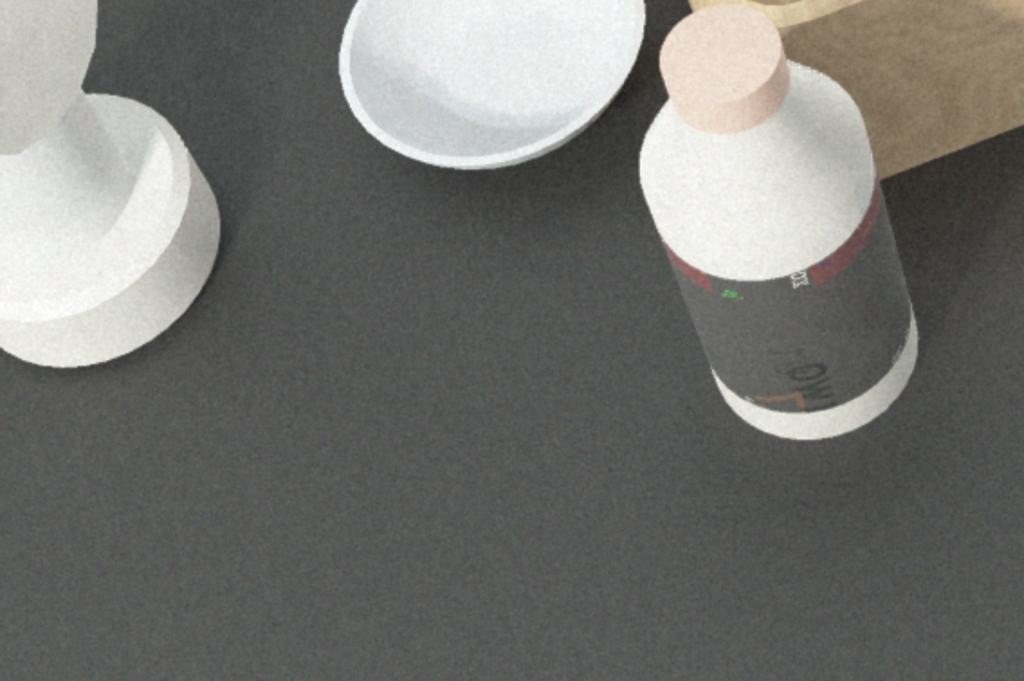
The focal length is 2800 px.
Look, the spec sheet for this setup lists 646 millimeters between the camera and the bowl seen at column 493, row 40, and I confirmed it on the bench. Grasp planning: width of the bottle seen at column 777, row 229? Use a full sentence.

The true width of the bottle seen at column 777, row 229 is 42 millimeters.

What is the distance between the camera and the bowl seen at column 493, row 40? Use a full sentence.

Relative to the camera, the bowl seen at column 493, row 40 sits at a depth of 646 millimeters.

